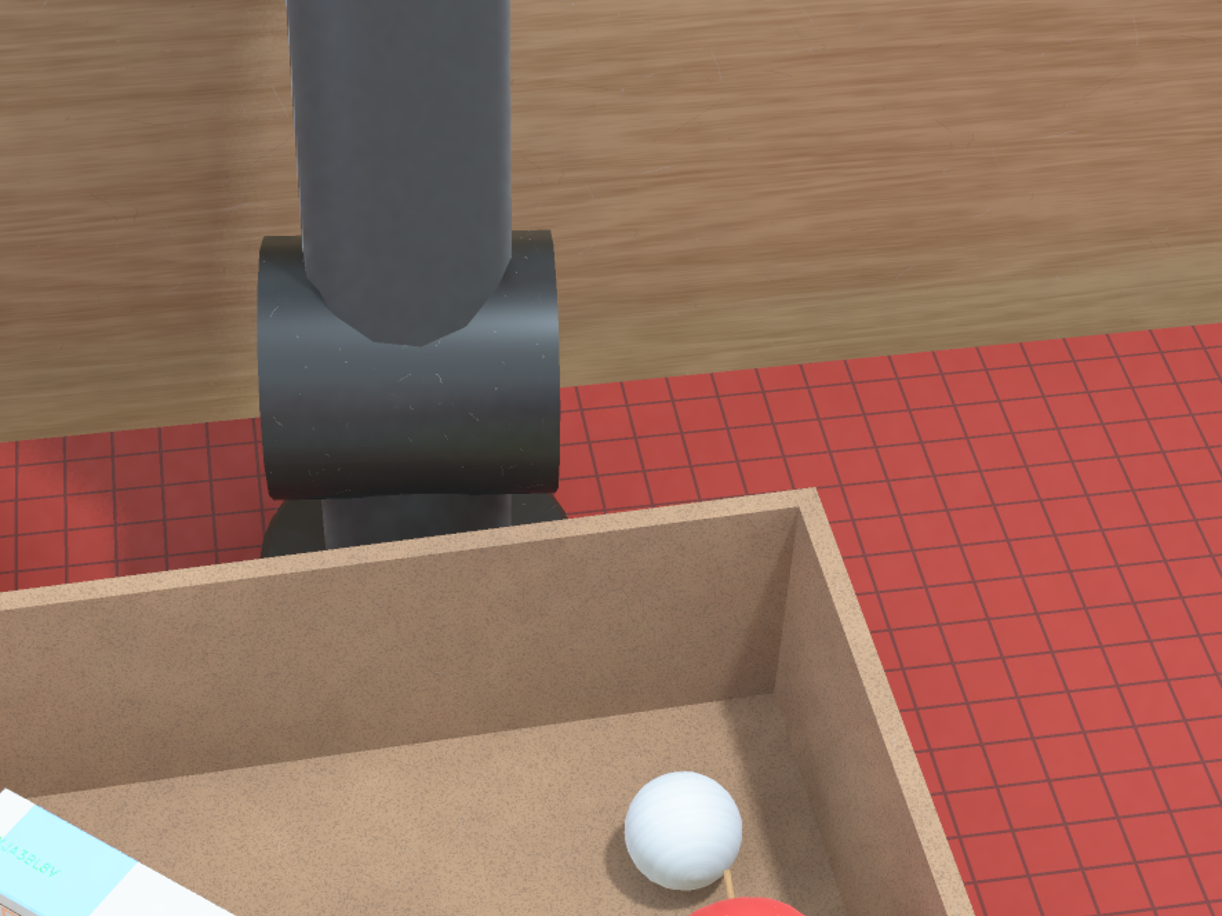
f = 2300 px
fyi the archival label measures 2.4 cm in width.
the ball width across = 5 cm
